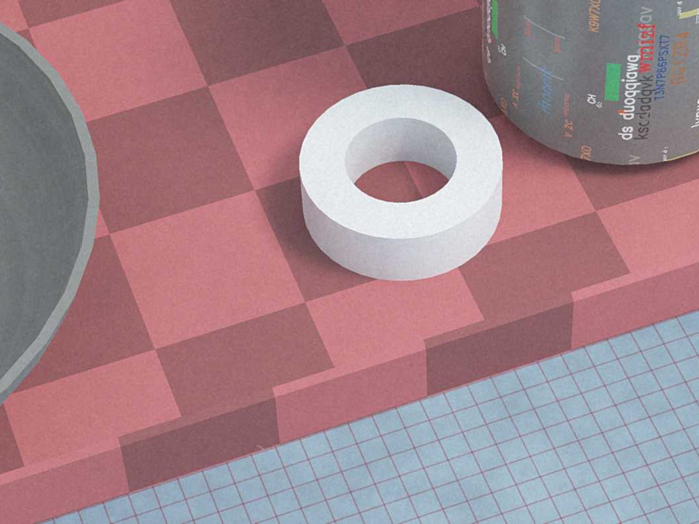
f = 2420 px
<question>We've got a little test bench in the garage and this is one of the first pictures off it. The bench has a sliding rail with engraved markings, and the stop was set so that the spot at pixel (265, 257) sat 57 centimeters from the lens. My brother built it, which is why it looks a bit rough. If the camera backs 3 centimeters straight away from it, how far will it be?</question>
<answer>60 centimeters</answer>
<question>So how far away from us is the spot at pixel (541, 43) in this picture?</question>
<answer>56 centimeters</answer>
